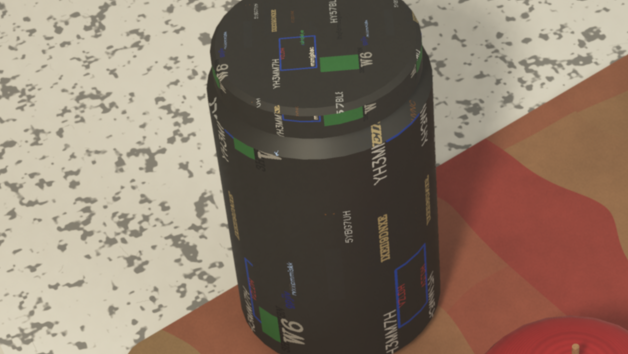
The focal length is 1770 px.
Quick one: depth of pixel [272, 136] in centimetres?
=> 63.1 cm
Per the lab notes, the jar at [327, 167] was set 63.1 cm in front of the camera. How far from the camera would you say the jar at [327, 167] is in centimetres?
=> 63.1 cm
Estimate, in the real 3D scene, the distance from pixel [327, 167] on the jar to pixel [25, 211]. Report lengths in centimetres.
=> 21.5 cm
